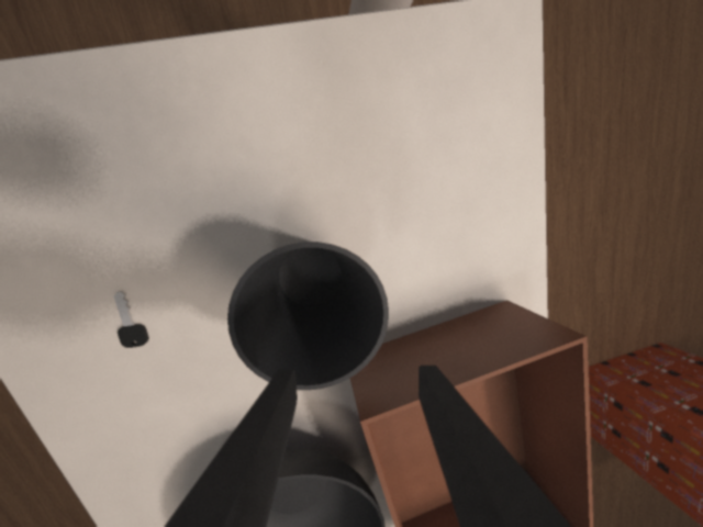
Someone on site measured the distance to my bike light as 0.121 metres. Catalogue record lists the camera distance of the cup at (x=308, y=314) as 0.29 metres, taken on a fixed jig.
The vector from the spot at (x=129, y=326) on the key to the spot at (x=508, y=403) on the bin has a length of 0.535 metres.
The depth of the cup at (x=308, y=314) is 0.29 metres.
